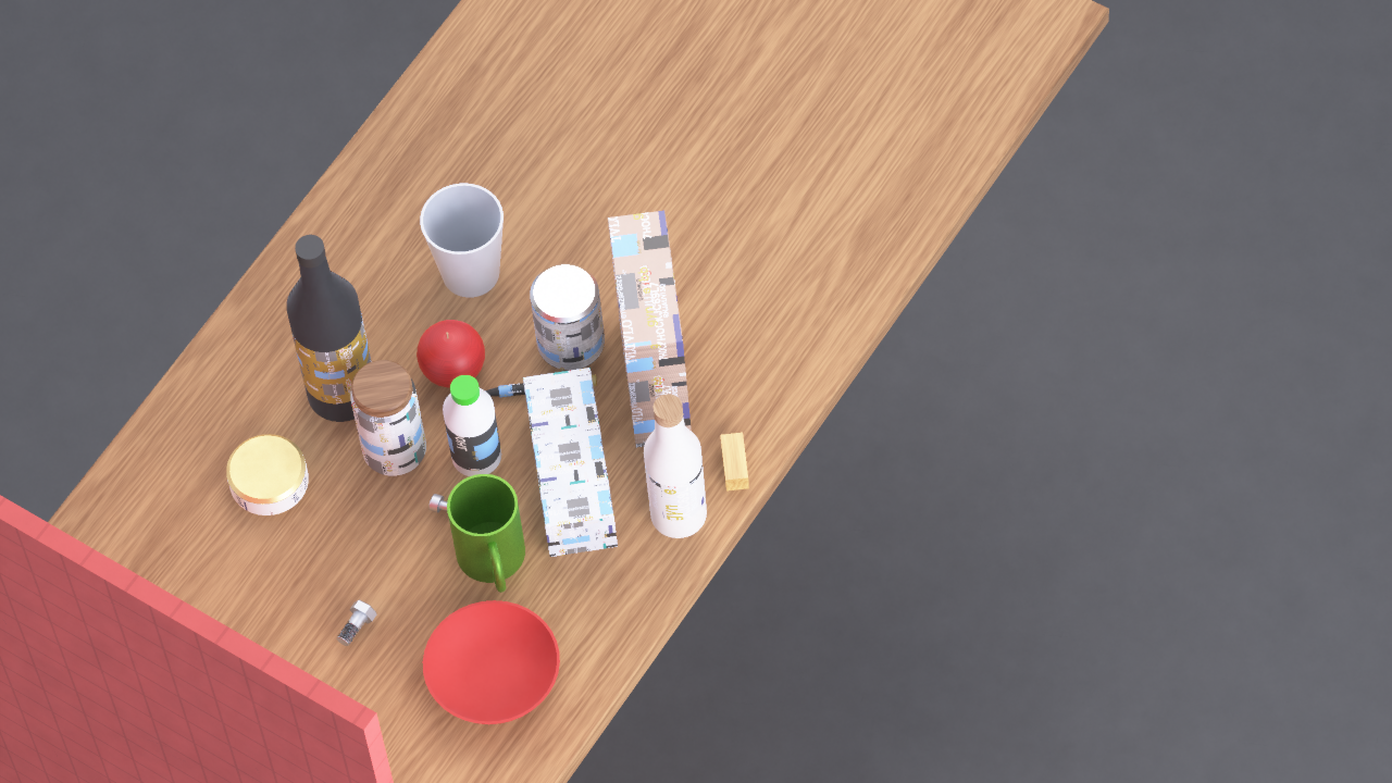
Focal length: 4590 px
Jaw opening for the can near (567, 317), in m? 0.07
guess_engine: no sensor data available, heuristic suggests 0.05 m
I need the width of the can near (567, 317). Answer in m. 0.07
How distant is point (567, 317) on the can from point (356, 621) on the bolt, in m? 0.39
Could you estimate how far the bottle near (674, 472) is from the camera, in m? 4.76
